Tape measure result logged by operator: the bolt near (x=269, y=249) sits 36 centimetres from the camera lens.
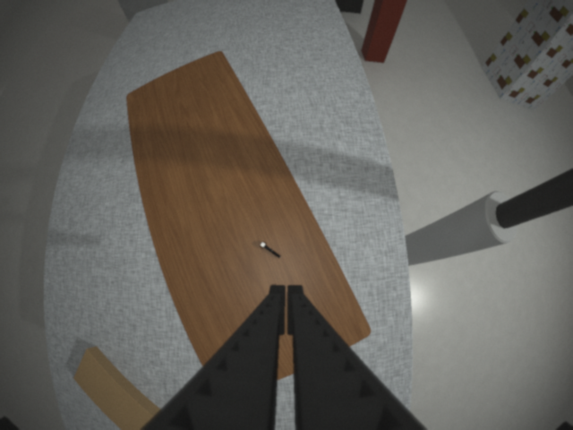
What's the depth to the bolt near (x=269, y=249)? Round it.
36 centimetres

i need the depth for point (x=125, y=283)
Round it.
35 centimetres

